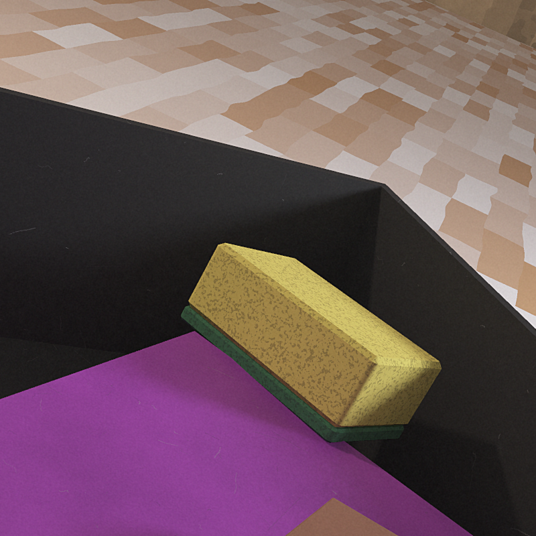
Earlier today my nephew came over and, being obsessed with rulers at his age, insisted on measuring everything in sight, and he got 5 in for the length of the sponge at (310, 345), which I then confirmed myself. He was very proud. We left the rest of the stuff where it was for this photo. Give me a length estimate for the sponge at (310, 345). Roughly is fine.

5 in.

